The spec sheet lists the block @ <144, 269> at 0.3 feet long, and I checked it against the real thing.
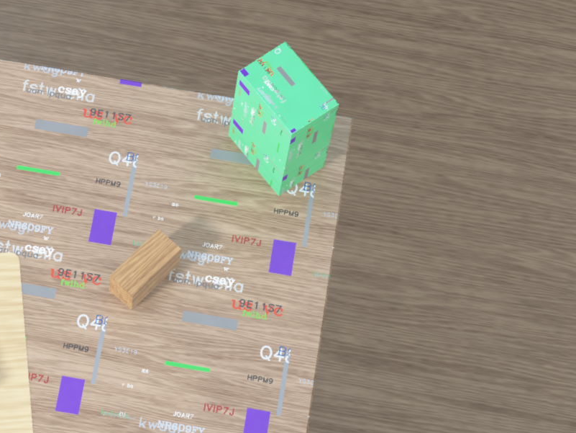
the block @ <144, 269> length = 0.3 feet
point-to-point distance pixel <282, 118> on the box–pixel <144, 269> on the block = 0.8 feet
